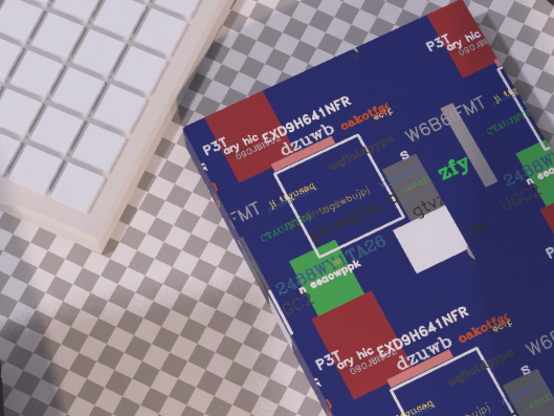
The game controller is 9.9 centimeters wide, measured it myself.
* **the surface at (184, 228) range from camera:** 86.2 centimeters
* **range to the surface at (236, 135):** 85.4 centimeters
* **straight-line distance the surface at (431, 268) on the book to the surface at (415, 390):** 5 centimeters
